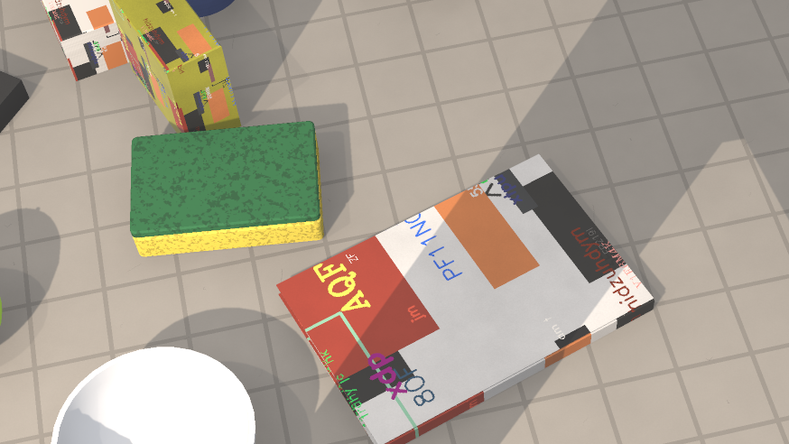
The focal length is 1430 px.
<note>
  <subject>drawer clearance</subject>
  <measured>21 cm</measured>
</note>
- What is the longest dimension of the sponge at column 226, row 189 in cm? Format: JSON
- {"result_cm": 10.9}
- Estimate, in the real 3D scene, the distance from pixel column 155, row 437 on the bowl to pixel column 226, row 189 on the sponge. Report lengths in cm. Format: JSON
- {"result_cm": 15.4}
